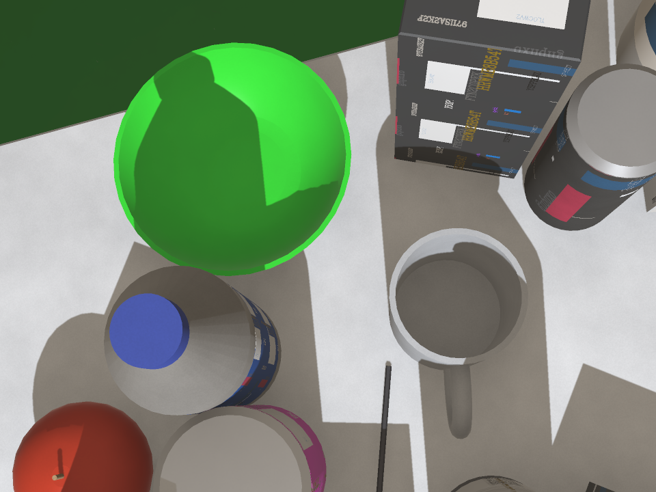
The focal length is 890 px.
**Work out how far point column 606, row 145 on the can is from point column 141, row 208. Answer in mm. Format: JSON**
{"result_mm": 259}

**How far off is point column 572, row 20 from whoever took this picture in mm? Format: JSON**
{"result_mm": 352}

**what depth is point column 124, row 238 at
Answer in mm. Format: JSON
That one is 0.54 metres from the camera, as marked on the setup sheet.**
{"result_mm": 540}

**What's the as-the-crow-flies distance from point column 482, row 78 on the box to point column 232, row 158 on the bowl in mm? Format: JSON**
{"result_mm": 200}

